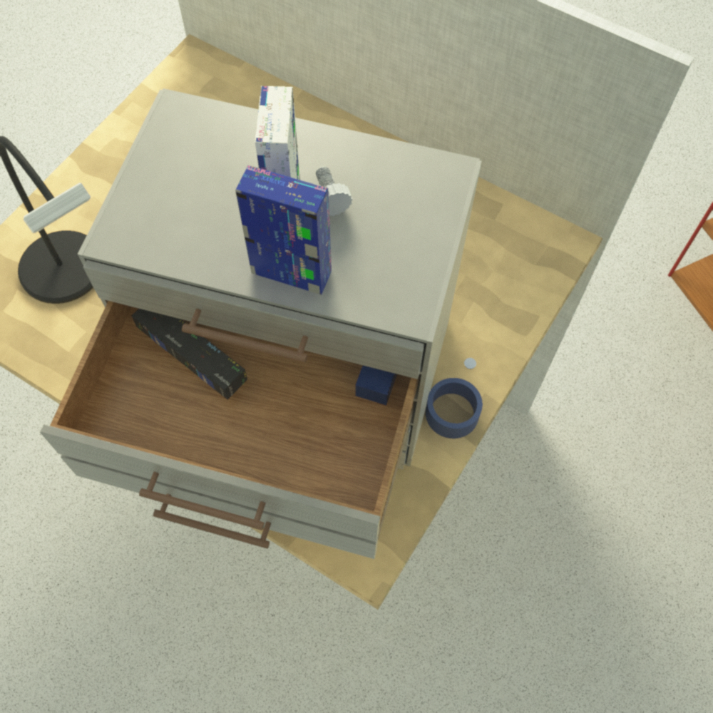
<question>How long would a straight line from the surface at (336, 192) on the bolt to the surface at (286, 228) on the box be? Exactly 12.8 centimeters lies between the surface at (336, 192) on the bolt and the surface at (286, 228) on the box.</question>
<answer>12.8 centimeters.</answer>
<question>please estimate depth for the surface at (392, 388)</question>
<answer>107.6 centimeters.</answer>
